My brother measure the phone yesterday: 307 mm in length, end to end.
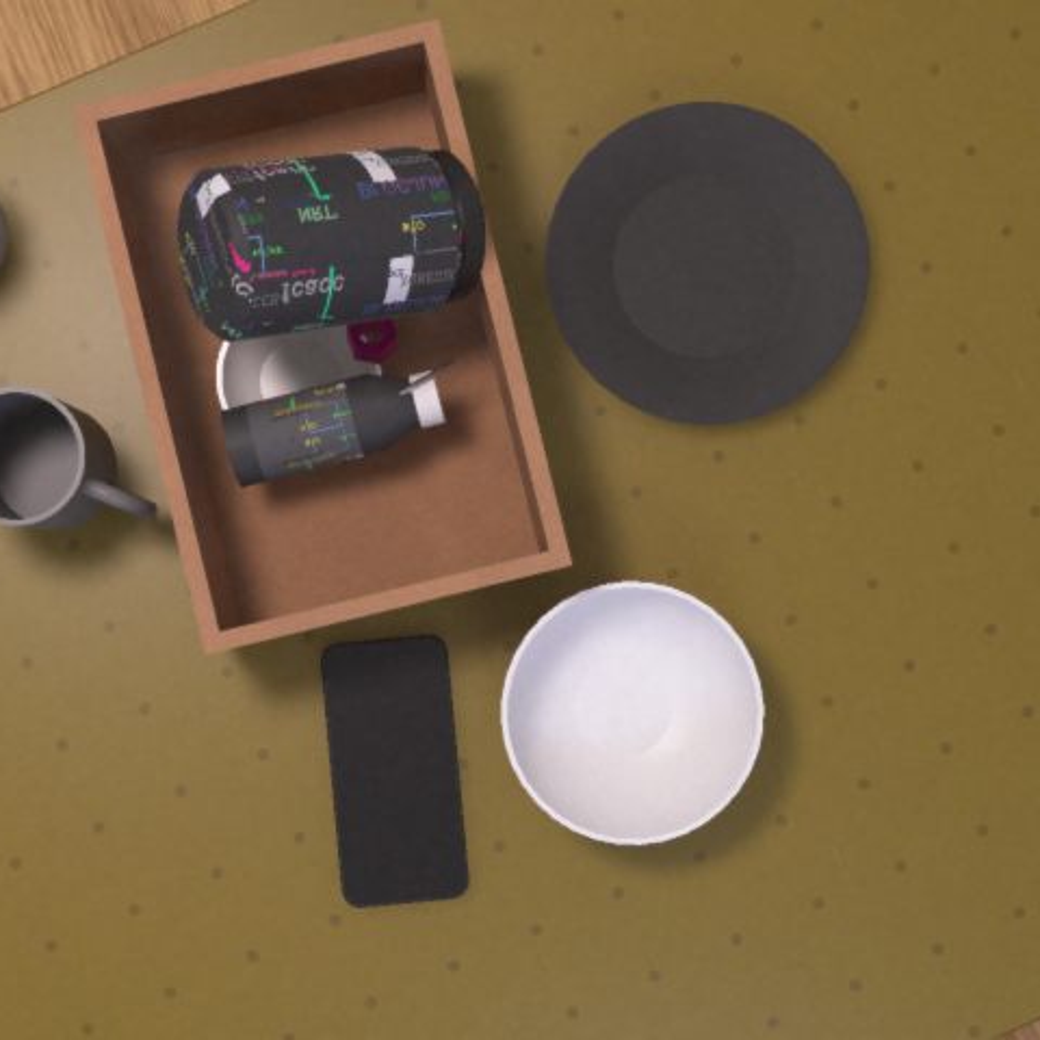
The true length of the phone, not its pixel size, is 307 mm.
